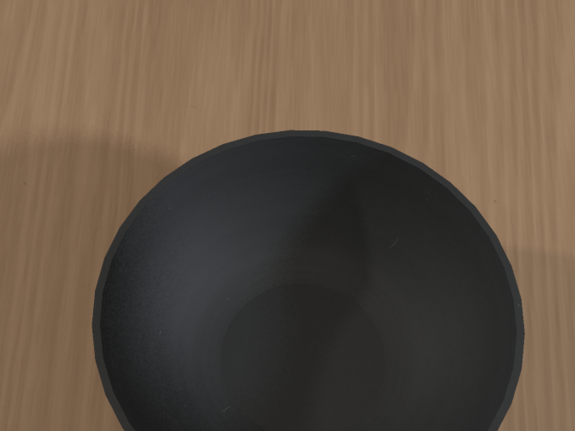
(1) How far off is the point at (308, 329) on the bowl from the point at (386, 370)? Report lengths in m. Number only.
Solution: 0.036
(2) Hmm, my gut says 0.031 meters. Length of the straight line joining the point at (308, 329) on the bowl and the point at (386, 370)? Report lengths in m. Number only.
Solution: 0.036
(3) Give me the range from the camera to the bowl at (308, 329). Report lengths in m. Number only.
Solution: 0.502
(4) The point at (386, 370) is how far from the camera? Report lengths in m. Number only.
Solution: 0.495
